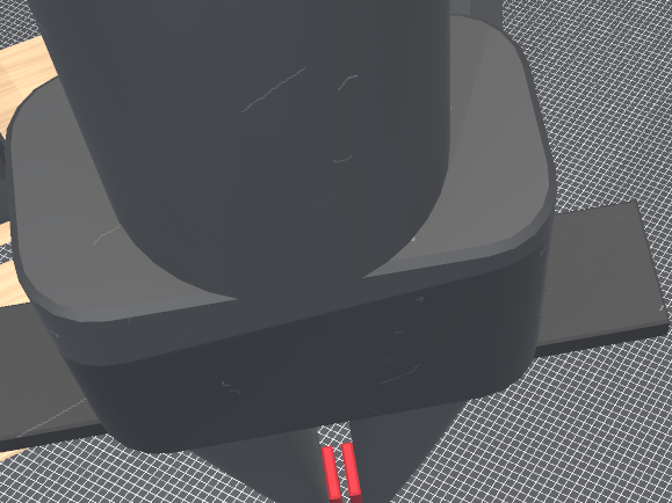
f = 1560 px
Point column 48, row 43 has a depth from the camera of 0.17 metres.
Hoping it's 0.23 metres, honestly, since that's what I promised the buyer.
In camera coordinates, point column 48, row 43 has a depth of 0.17 metres.
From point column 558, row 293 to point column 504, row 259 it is 0.05 metres.
